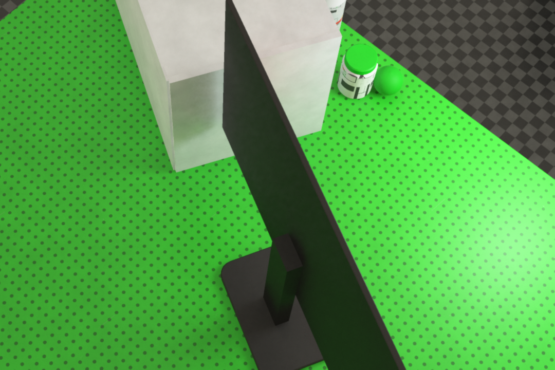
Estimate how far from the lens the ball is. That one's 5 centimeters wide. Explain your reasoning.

Real size ~ 5.0 cm (given)
Endpoints: (375, 76), (402, 84)
Size in pixels = sqrt((402 - 375)**2 + (84 - 76)**2) = 28 px
Focal length ~ 950 px
Depth = focal length * real size / size in pixels = 950 * 5.0 / 28 = 169.6 cm
